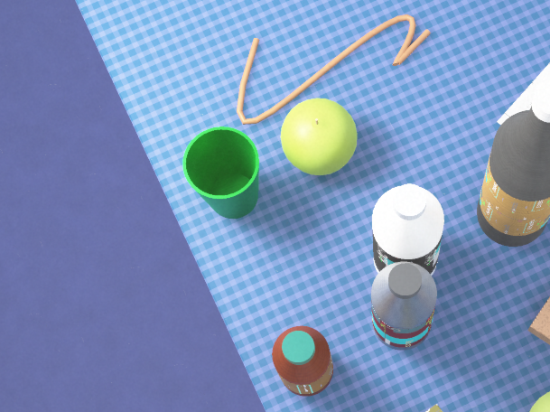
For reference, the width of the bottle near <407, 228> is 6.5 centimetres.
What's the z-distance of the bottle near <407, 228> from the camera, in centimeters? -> 106 centimetres.
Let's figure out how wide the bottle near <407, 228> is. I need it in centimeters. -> 6.5 centimetres.
